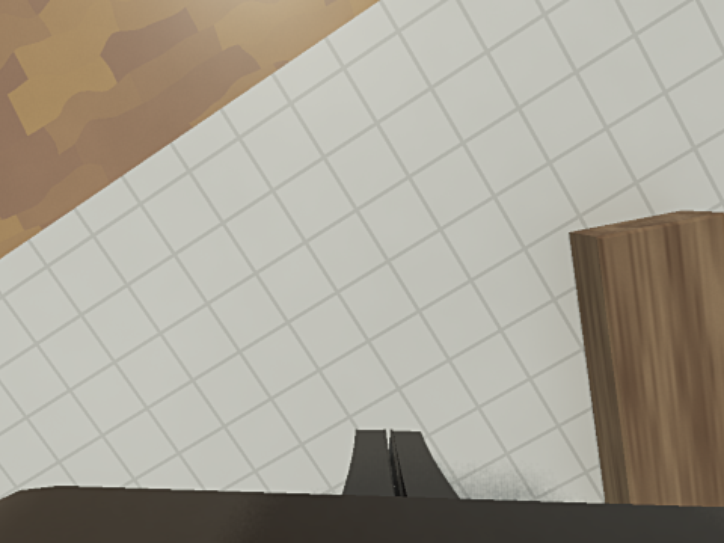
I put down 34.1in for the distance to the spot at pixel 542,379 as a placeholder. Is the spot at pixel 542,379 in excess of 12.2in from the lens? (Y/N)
N
